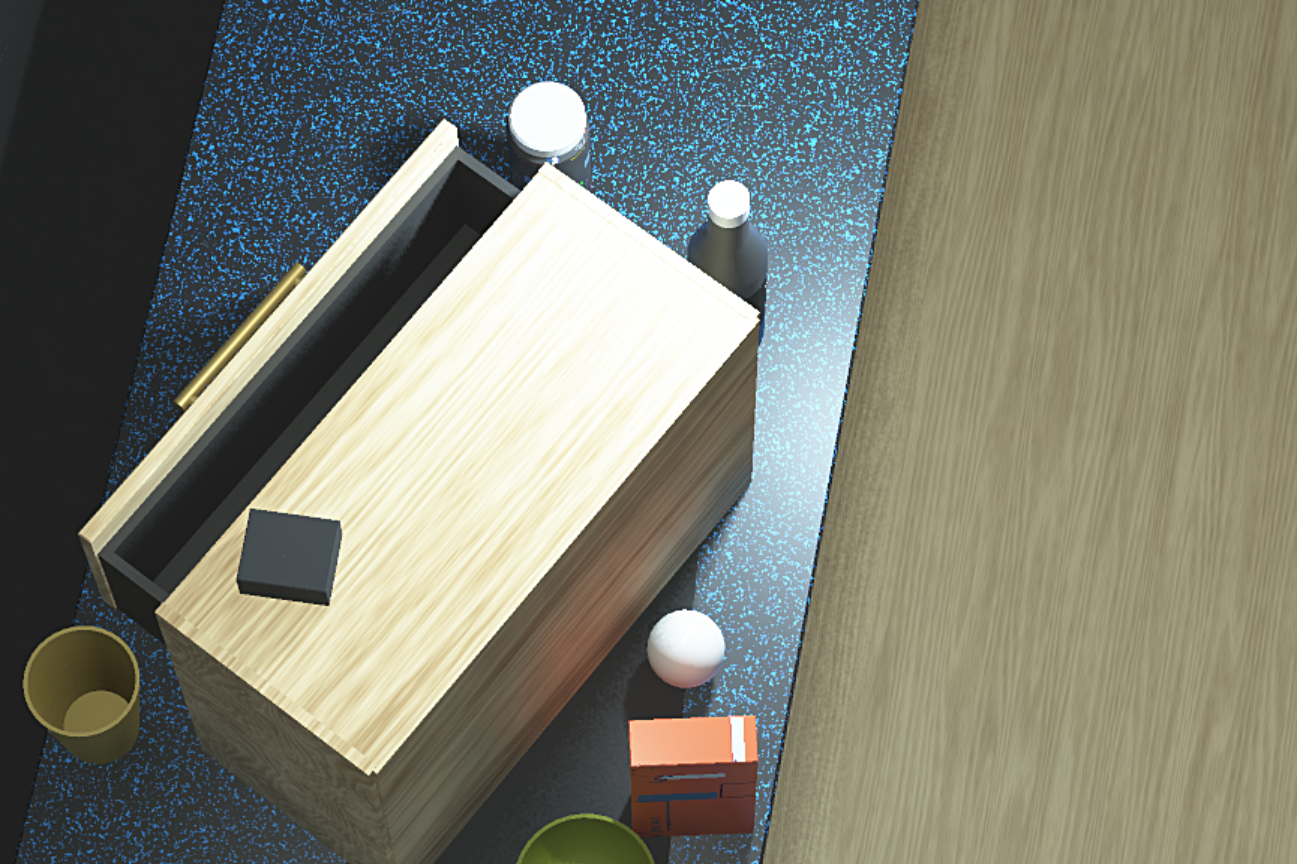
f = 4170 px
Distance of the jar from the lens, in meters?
3.16

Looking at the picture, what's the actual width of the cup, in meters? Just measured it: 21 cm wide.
0.21

